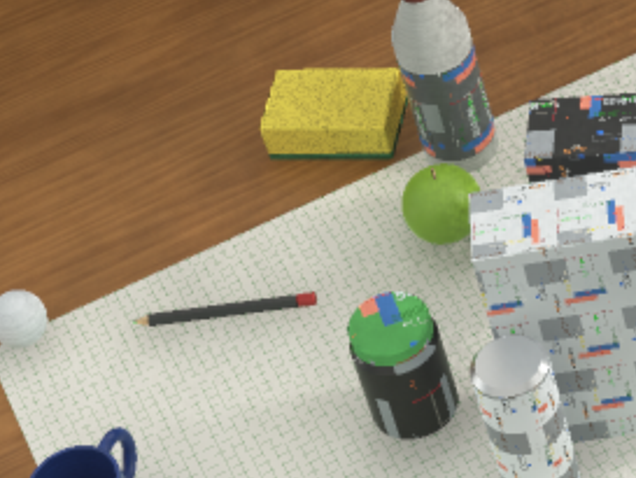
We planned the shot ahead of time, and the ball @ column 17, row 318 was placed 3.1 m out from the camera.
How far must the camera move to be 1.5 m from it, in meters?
1.6 m.

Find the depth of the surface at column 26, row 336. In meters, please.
3.11 m.

